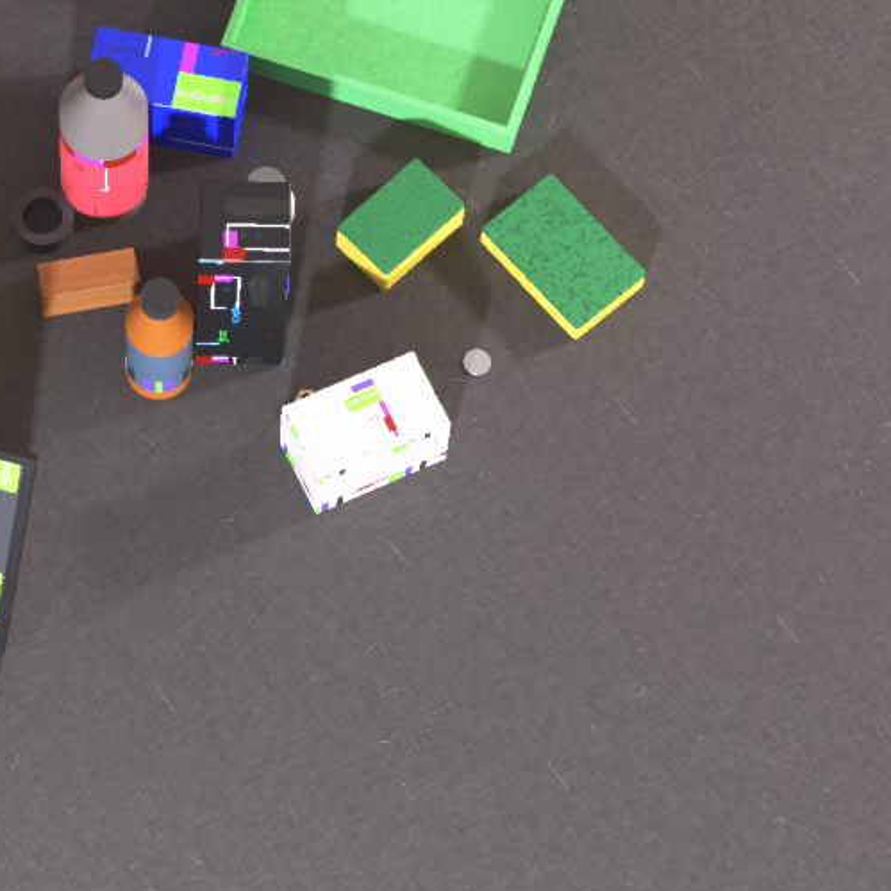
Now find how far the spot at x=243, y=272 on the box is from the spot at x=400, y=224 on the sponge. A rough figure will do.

0.2m.

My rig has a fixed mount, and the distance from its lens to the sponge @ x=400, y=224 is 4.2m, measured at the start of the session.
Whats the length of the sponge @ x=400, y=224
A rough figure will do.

0.1m.

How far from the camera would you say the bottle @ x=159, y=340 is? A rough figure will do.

4.1m.

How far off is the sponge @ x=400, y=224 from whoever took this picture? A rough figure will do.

4.2m.

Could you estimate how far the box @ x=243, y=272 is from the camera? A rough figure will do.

4m.

